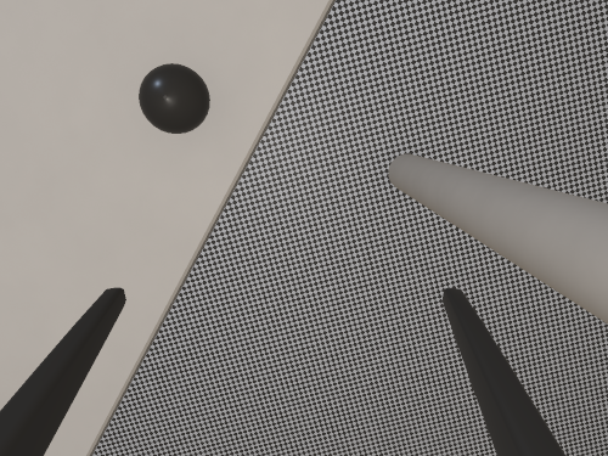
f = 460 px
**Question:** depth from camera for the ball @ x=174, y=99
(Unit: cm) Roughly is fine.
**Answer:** Roughly 25 cm

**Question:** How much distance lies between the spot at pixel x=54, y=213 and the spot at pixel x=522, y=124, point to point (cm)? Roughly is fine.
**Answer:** Roughly 107 cm

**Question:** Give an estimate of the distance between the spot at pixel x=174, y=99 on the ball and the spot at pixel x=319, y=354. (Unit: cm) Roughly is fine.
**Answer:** Roughly 104 cm

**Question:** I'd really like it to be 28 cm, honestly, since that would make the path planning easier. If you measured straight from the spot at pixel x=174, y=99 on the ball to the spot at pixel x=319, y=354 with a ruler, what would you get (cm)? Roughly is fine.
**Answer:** Roughly 104 cm

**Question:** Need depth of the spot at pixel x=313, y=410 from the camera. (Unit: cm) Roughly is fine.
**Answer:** Roughly 124 cm

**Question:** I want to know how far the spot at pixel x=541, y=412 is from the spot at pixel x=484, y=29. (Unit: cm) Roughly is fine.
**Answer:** Roughly 101 cm

